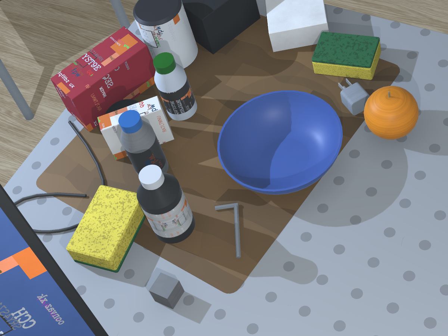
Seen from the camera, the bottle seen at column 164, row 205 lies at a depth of 1156 millimetres.
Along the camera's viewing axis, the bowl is 1280 millimetres out.
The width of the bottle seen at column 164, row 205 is 55 millimetres.
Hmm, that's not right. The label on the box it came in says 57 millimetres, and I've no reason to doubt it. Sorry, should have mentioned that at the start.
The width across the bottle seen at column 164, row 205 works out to 57 millimetres.
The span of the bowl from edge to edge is 173 millimetres.
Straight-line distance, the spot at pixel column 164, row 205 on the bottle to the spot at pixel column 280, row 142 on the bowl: 220 millimetres.
